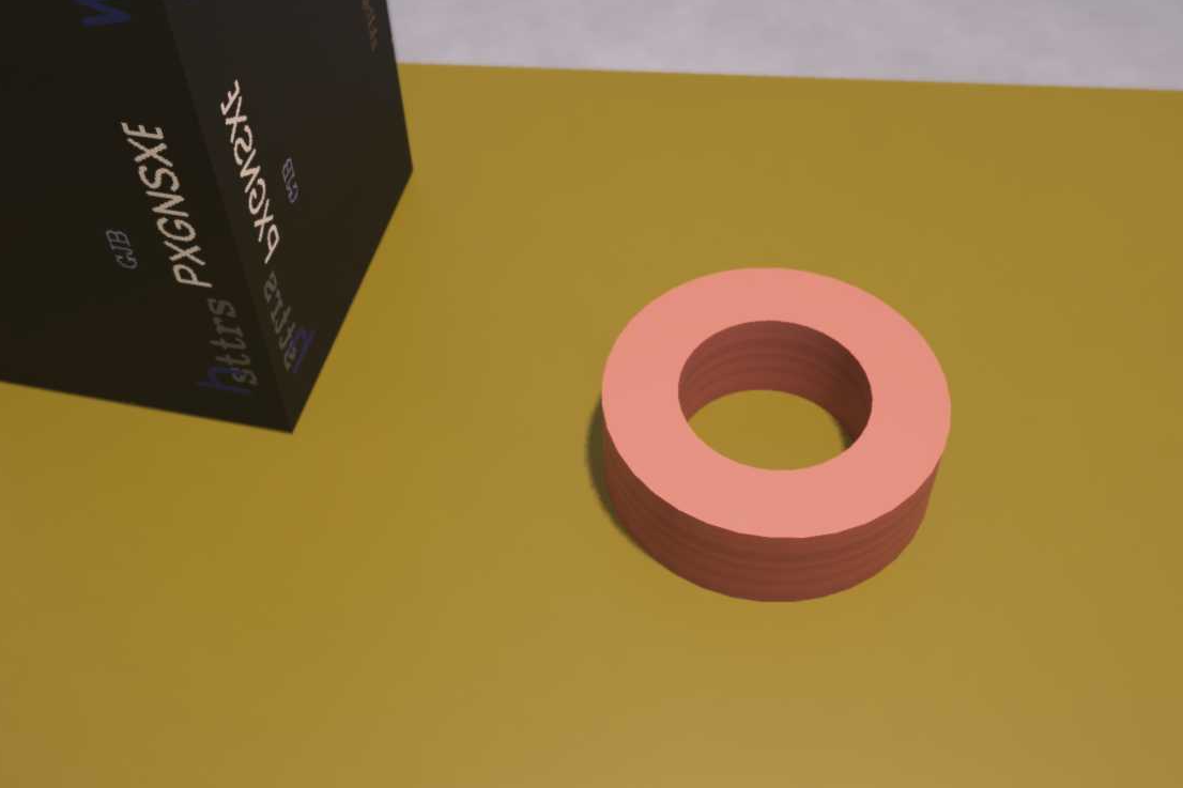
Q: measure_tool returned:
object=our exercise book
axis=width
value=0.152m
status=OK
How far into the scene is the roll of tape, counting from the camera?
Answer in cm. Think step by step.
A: Physical span ≈ 5.5 cm
Edge pixels: (603, 435), (947, 435)
Apparent span = 947 - 603 = 344 px
Focal length ≈ 1410 px
Distance from the camera = focal length · physical span / apparent span = 1410 · 5.5 / 344 = 22.5 cm
